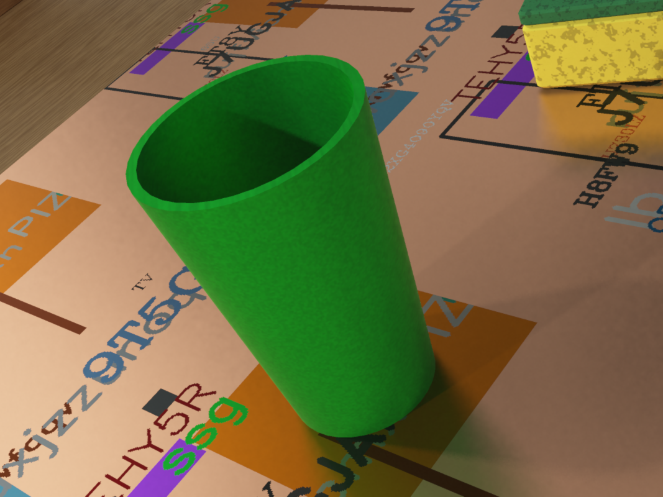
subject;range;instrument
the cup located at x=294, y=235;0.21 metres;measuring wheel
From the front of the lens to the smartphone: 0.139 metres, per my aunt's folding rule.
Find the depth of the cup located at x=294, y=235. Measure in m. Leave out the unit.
0.21
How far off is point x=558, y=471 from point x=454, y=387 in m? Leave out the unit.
0.038
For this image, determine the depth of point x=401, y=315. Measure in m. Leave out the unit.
0.241
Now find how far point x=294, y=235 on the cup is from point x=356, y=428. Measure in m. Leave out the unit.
0.066
